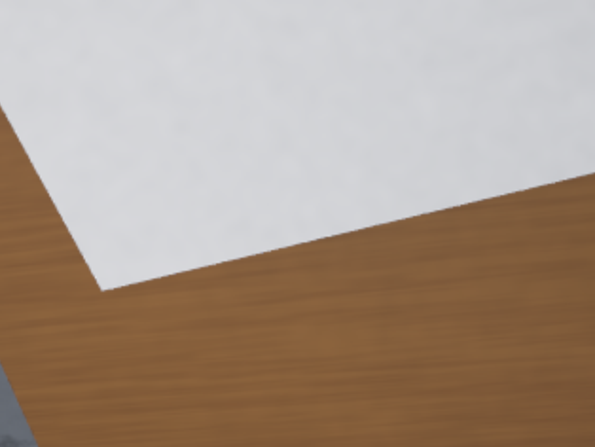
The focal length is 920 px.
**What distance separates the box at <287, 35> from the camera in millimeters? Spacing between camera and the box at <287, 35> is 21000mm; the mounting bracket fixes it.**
Roughly 305mm. The 21000mm figure must have the wrong number or unit.

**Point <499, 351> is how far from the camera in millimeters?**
~460mm

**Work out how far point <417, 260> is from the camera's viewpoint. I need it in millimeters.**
~428mm

